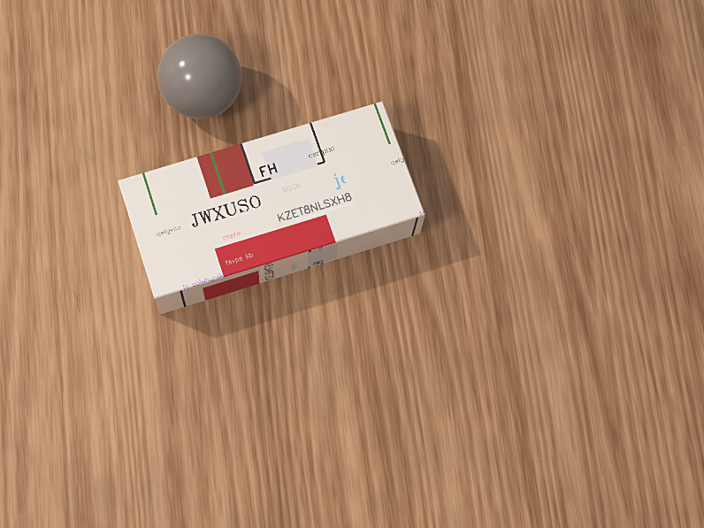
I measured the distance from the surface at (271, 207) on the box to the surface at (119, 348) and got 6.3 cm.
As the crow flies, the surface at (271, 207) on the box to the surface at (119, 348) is 6.3 cm.
